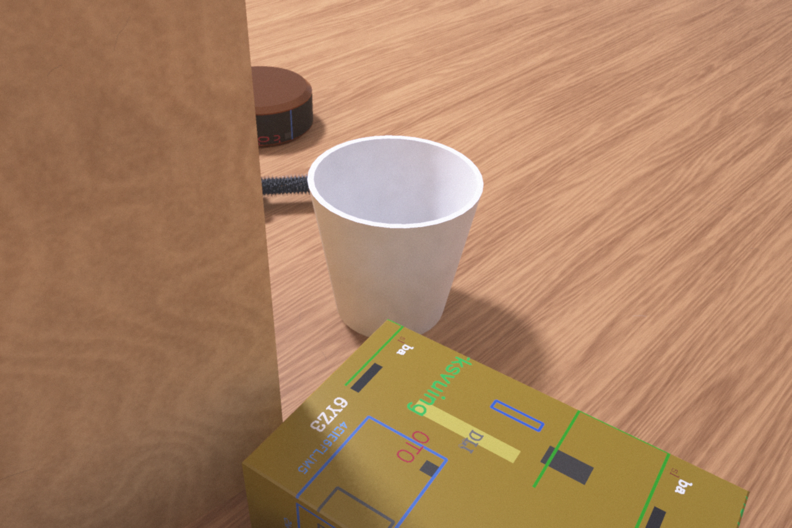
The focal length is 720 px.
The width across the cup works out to 8 cm.
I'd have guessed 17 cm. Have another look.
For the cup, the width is 8 cm.
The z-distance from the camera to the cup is 35 cm.
